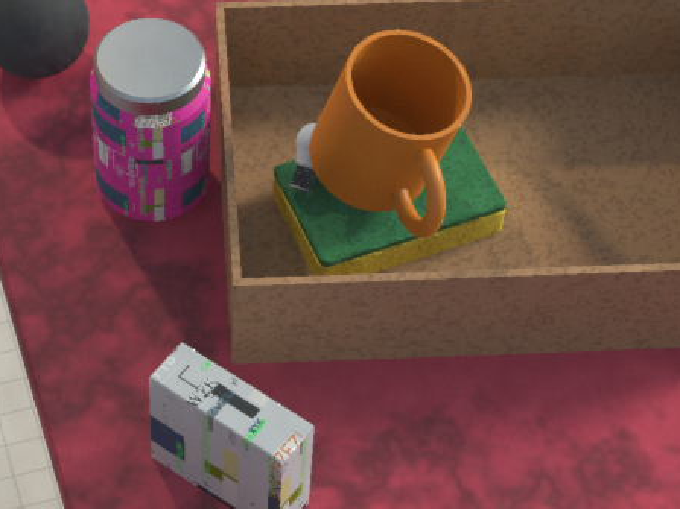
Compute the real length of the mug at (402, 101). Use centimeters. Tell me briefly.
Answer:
10 cm.
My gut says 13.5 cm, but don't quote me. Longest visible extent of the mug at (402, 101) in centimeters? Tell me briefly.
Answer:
That's around 10 cm.
